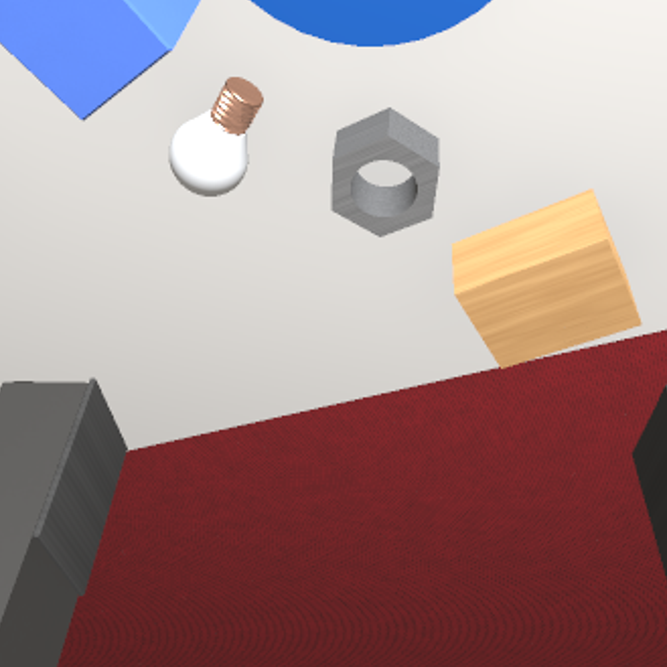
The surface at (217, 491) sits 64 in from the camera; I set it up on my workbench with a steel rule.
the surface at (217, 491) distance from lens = 64 in
